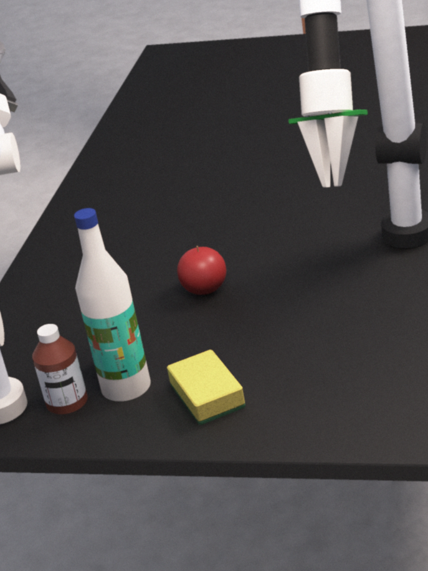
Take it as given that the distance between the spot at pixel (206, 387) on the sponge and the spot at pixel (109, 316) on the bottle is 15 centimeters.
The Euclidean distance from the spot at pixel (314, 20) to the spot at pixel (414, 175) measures 47 centimeters.
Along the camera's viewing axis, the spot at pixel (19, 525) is 225 centimeters out.
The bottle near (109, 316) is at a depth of 146 centimeters.
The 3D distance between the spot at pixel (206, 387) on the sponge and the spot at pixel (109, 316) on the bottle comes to 15 centimeters.
